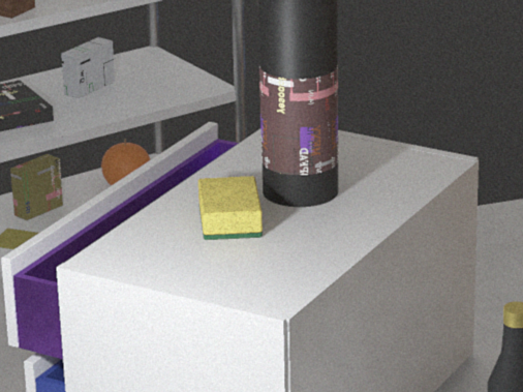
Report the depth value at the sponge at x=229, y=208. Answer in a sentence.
It's 8.1 feet away.
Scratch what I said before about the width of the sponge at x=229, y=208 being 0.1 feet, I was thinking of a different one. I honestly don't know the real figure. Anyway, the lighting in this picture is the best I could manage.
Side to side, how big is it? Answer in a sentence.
My estimate is 0.2 feet.
